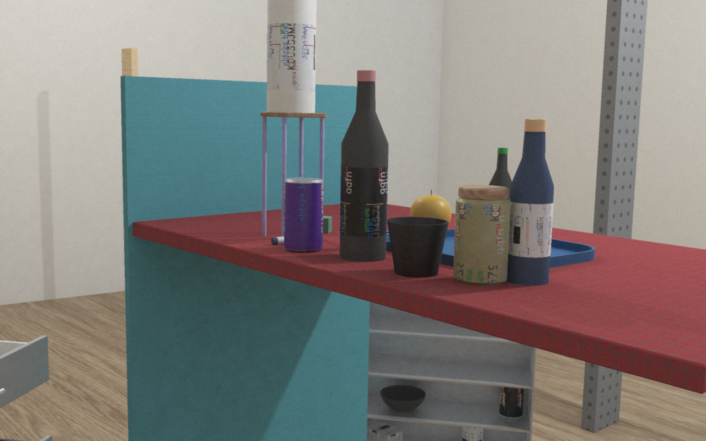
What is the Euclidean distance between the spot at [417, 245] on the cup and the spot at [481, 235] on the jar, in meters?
0.099

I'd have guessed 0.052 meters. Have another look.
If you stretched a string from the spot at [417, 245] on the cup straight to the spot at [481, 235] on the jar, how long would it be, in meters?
0.099

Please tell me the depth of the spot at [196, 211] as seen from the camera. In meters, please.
1.748

